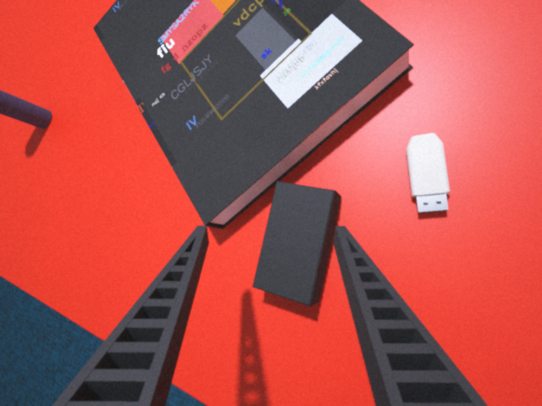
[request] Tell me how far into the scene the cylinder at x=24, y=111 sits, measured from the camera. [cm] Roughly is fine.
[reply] 30 centimeters
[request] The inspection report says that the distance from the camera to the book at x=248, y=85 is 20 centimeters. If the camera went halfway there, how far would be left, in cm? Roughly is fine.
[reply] 10 centimeters
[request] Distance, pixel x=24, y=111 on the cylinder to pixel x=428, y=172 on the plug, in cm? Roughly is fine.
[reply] 36 centimeters
